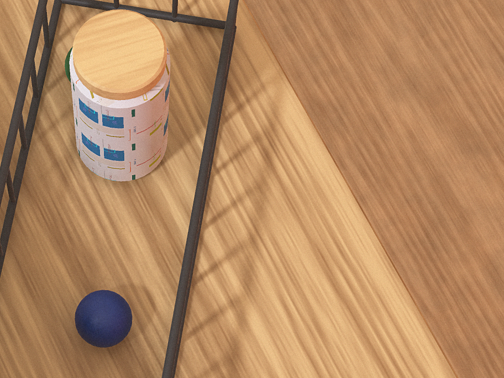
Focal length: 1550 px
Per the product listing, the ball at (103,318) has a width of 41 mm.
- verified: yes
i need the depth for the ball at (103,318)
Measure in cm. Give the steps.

Actual size ≈ 4.1 cm (as stated)
Opposite edges: (74, 318), (131, 318)
Apparent size = 131 - 74 = 57 px
Depth = focal length * actual size / apparent size = 1550 * 4.1 / 57 = 111.5 cm
